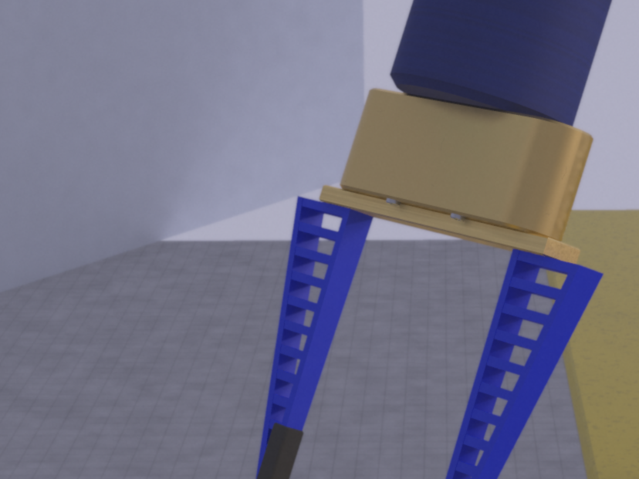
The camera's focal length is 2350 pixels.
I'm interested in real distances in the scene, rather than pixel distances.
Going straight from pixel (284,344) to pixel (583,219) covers 1561 mm.
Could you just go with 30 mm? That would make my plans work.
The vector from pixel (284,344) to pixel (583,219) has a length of 1561 mm.
